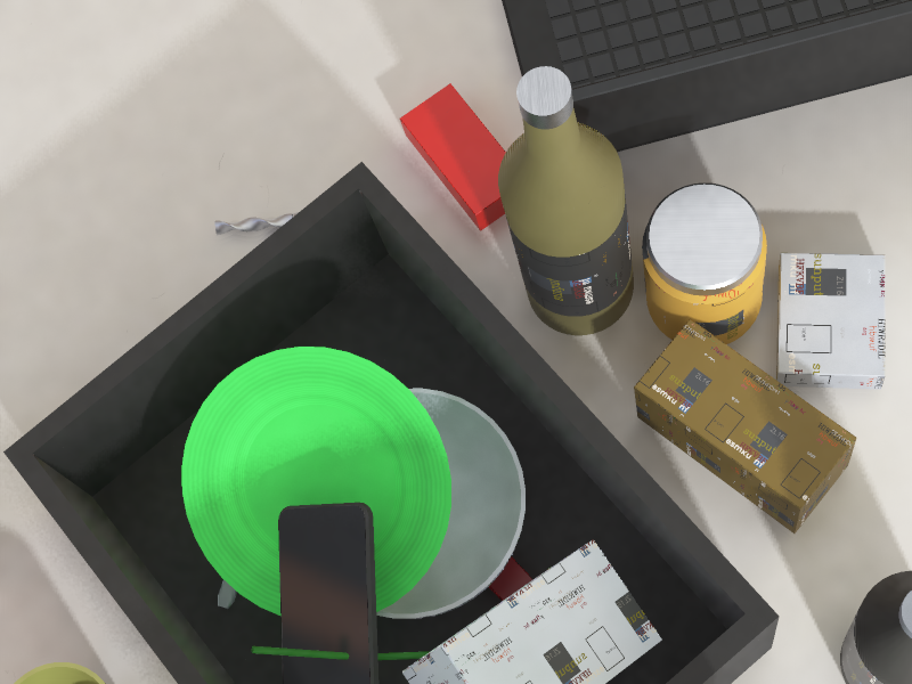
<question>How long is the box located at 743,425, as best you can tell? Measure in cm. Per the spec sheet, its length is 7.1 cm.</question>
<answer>7.1 centimeters</answer>
